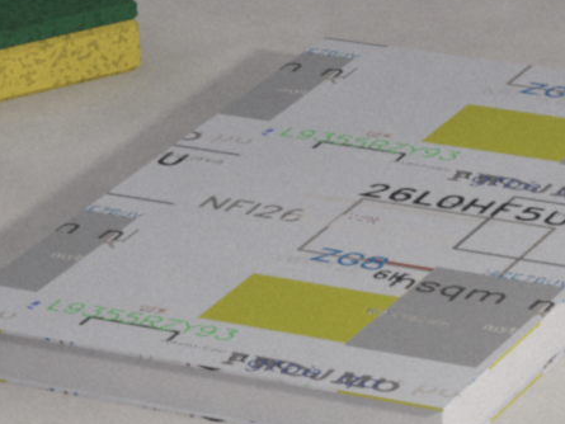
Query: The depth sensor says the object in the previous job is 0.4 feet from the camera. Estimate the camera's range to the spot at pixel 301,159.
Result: 4.3 feet.
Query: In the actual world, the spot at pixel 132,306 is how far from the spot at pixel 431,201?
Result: 0.3 feet.
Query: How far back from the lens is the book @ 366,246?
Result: 4.1 feet.
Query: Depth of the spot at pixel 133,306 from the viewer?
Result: 4 feet.
